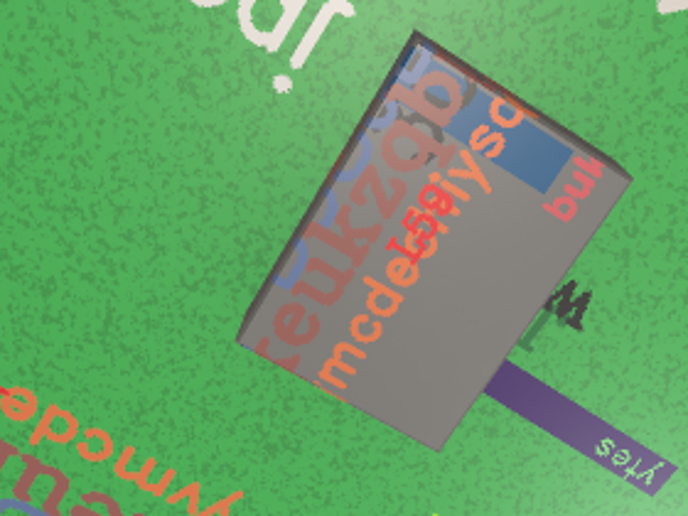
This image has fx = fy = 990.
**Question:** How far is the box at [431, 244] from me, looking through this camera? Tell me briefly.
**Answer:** Roughly 19.7 cm from the viewpoint.

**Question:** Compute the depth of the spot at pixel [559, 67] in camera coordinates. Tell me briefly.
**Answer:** 20.6 cm.

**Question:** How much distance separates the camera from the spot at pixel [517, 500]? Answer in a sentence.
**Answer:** The depth is 23.7 cm.

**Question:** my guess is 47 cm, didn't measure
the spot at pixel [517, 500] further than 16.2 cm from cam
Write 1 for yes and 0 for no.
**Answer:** 1

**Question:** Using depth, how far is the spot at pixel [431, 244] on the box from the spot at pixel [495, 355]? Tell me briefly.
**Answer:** Looks like 2.8 cm.

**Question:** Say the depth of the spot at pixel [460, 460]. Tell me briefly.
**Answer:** 23.4 cm from the camera.

